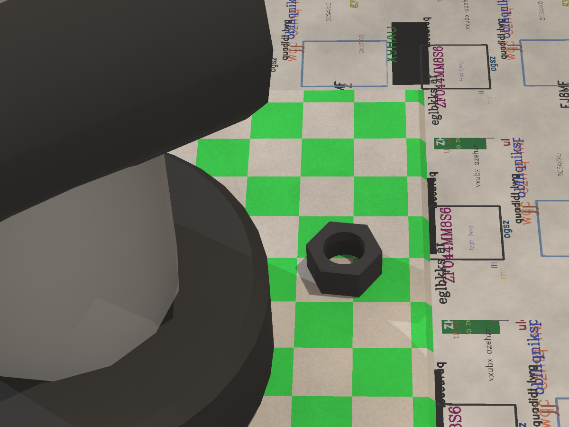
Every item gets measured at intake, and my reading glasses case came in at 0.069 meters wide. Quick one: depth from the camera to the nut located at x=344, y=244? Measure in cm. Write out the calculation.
Real size ~ 2.2 cm
Edges: (306, 255), (382, 262)
Size in pixels = sqrt((382 - 306)**2 + (262 - 255)**2) = 76 px
Focal length ~ 1530 px
Depth = focal length * real size / size in pixels = 1530 * 2.2 / 76 = 44.3 cm
